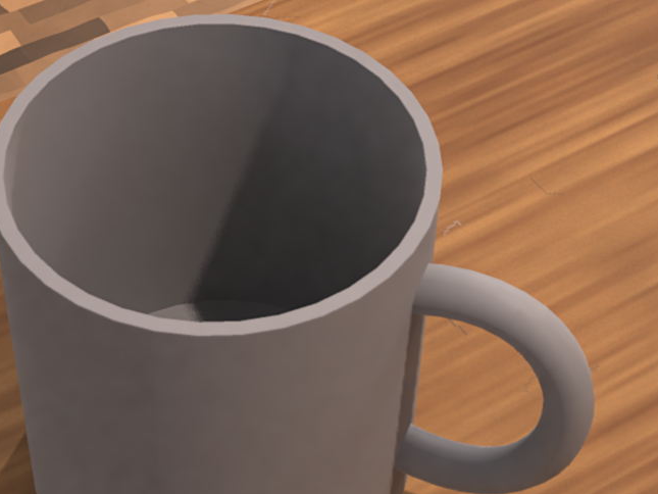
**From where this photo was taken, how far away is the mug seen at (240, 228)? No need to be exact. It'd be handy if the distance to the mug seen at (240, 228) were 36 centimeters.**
It's 39 centimeters away.

